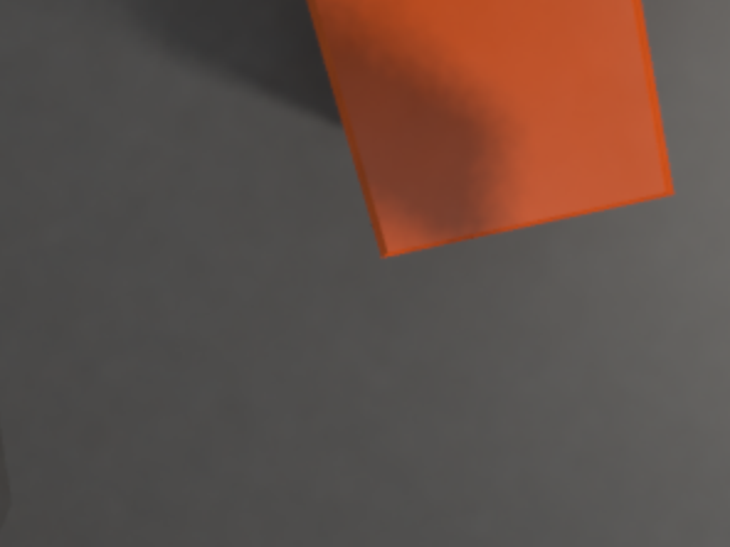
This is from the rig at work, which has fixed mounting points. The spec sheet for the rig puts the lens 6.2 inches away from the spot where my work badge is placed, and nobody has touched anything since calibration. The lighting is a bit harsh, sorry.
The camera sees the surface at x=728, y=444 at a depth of 7.7 inches.
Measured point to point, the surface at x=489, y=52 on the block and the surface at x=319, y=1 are 0.8 inches apart.
